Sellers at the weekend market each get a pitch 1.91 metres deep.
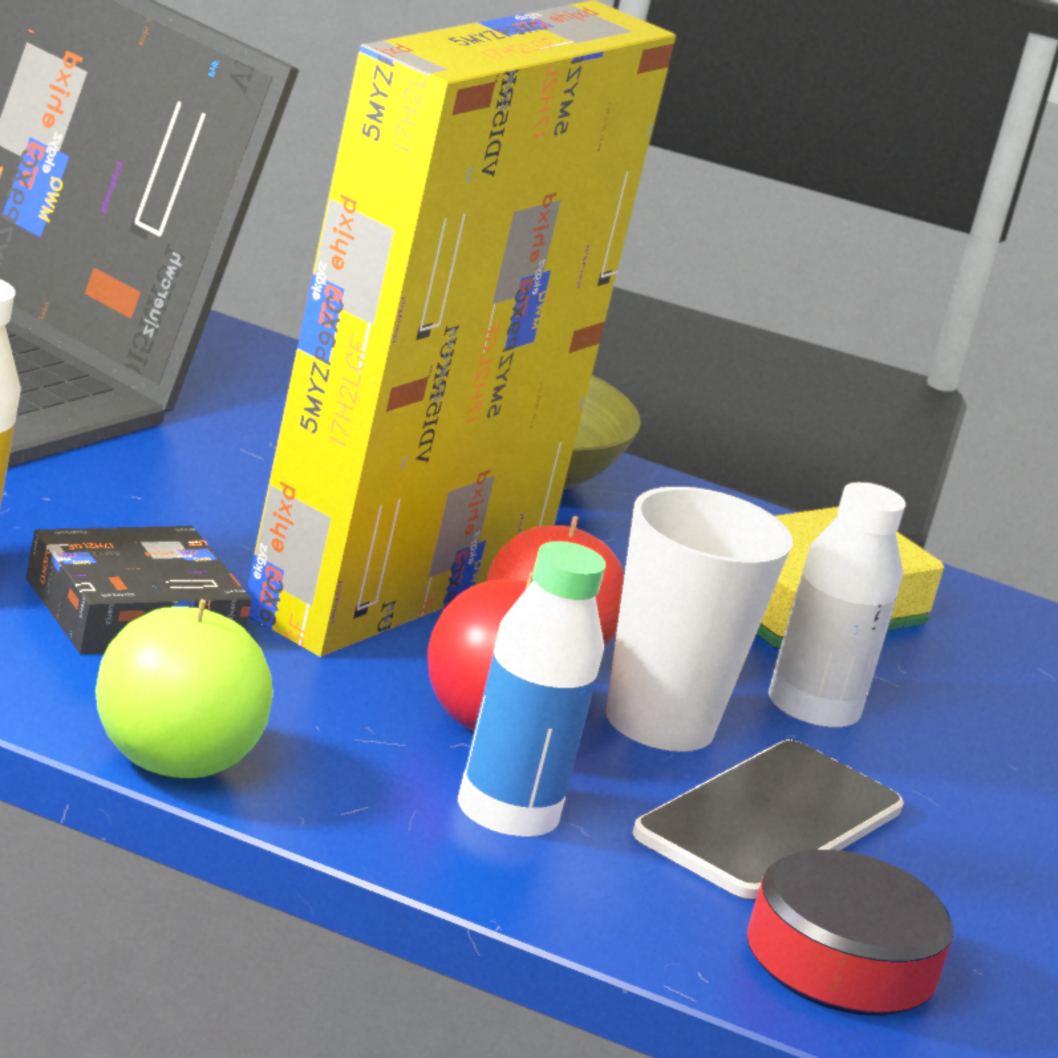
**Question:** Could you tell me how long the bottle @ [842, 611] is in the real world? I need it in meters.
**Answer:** 0.12 metres

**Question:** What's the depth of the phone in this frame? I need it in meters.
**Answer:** 1.64 metres

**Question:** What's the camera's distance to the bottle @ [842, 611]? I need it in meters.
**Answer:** 1.72 metres

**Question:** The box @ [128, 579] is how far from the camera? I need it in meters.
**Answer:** 1.68 metres

